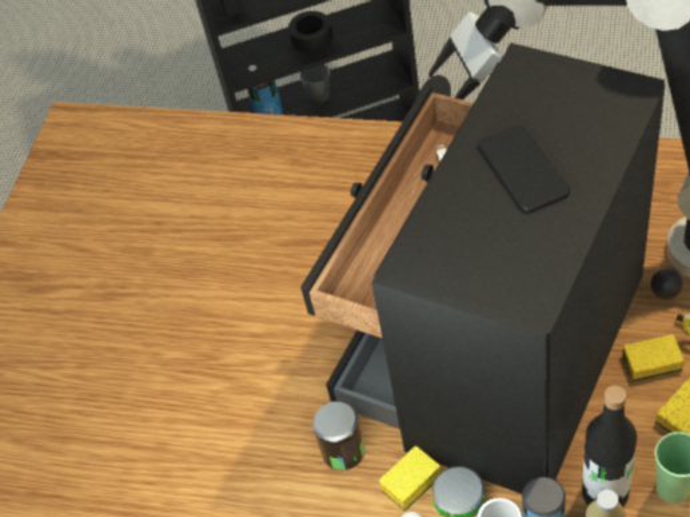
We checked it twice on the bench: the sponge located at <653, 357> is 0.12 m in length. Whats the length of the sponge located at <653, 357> 0.12 m.
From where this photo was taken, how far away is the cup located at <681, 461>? 2.37 m.
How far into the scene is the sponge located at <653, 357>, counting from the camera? 2.53 m.
